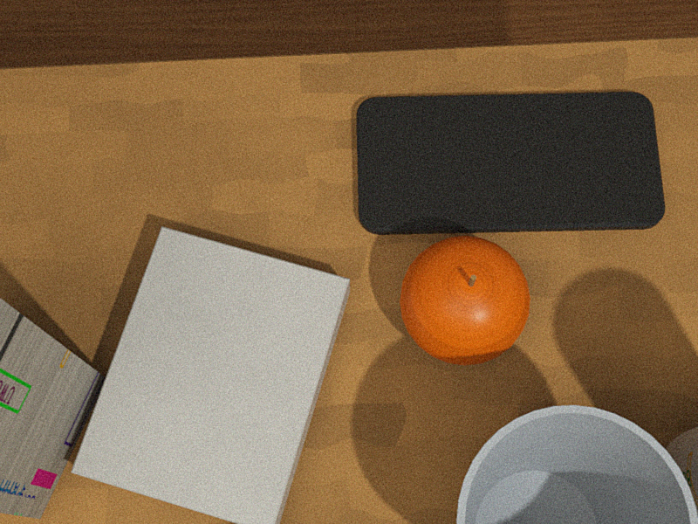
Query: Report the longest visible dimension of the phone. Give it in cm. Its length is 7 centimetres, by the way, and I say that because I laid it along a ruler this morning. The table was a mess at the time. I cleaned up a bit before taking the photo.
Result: 7 centimetres
